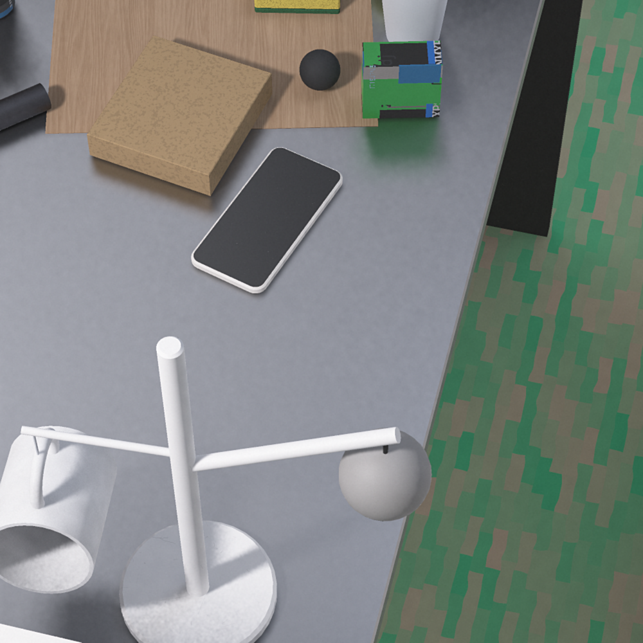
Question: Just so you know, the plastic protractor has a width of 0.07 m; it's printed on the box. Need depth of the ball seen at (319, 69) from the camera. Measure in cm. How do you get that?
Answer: Physical span ≈ 3.9 cm
Opposite edges: (305, 55), (334, 83)
Apparent span = √((334 - 305)² + (83 - 55)²) = 40 px
Focal length ≈ 1950 px
Distance = focal length · physical span / apparent span = 1950 · 3.9 / 40 = 190.1 cm
